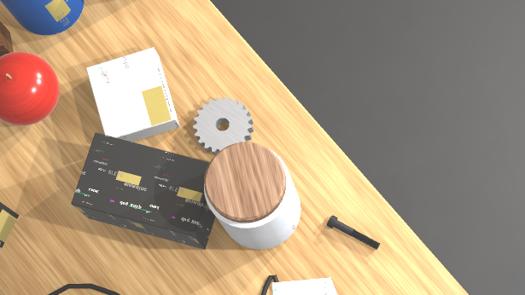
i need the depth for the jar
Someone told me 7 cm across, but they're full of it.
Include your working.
True span ≈ 7.5 cm
Endpoints: (216, 216), (289, 174)
Span in pixels = √((289 - 216)² + (216 - 174)²) = 84 px
Focal length ≈ 1280 px
Distance from the camera = focal length · true span / span in pixels = 1280 · 7.5 / 84 = 114.3 cm
